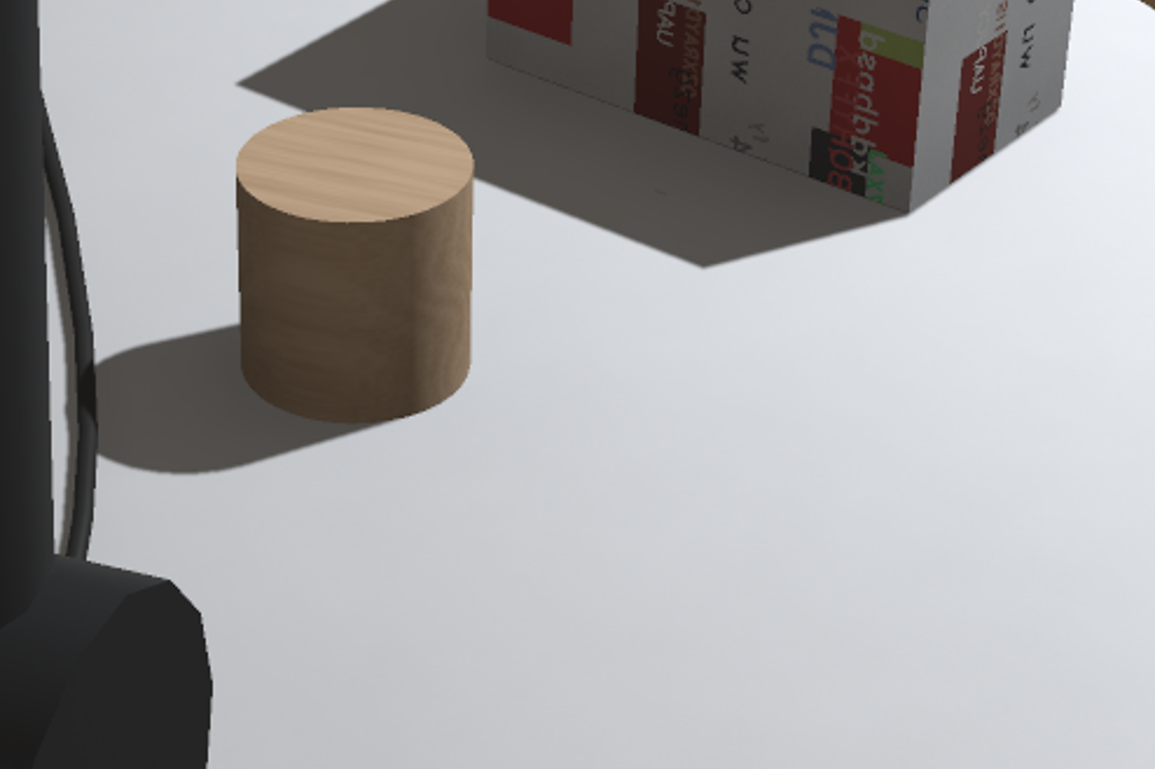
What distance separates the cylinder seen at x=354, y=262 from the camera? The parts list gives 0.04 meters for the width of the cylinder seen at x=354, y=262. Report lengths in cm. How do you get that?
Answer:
Real size = 4.0 cm (from the question)
Edge pixels: (239, 265), (471, 265)
Size in the image = 471 - 239 = 232 px
Focal length ≈ 3490 px
Distance = focal length · real size / size in the image = 3490 · 4.0 / 232 = 60.2 cm
